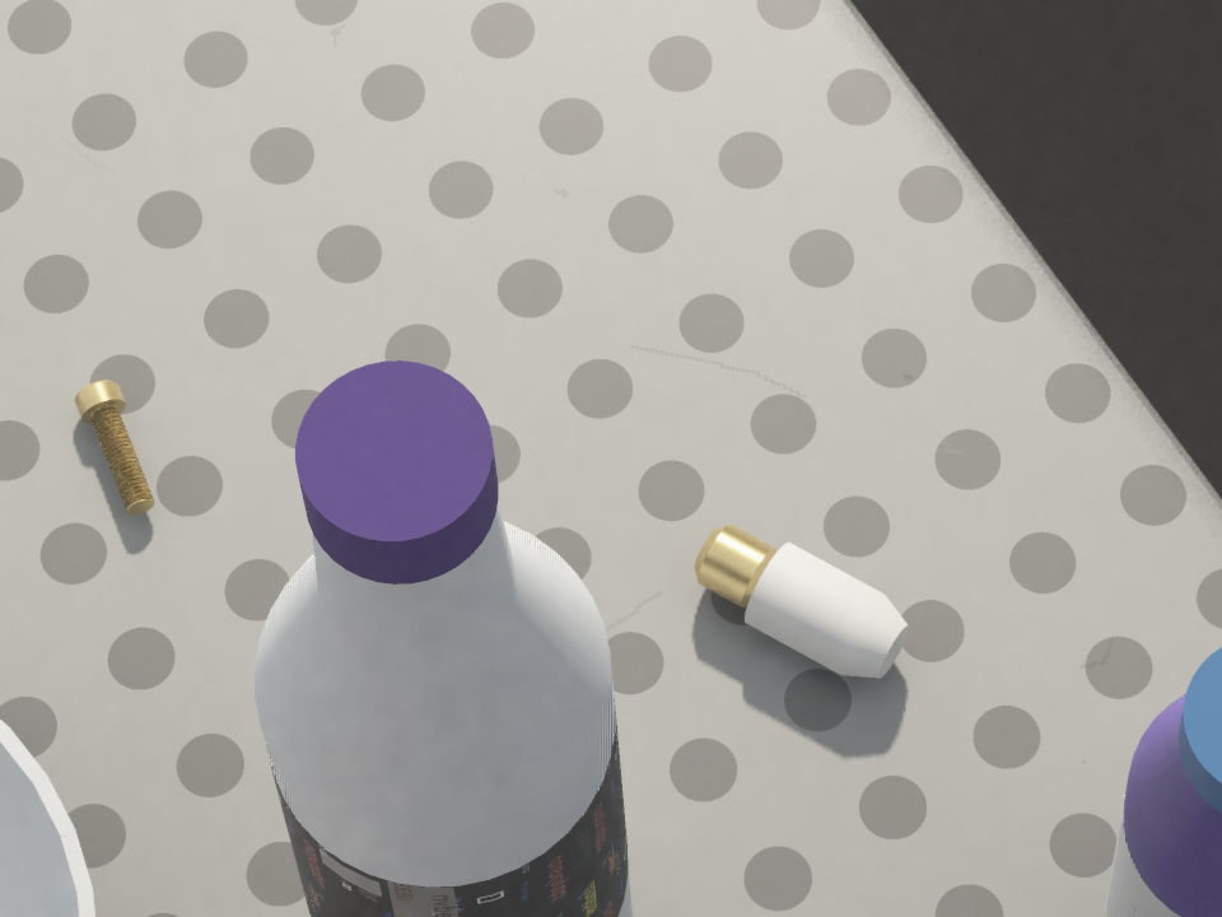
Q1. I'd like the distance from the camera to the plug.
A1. About 1012 mm.

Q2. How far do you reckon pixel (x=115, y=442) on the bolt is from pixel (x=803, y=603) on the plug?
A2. About 143 mm.

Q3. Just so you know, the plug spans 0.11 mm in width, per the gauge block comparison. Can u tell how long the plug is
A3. About 44 mm.

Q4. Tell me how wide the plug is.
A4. That 0.11 mm doesn't fit this picture. I'd estimate 18 mm.

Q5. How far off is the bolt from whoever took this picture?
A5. About 1037 mm.

